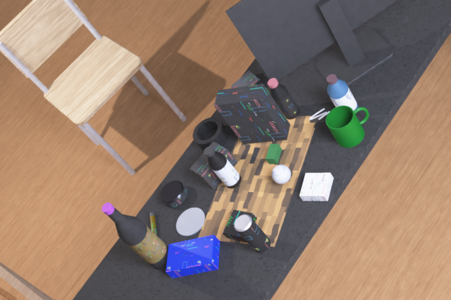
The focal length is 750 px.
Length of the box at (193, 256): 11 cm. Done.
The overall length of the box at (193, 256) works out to 11 cm.
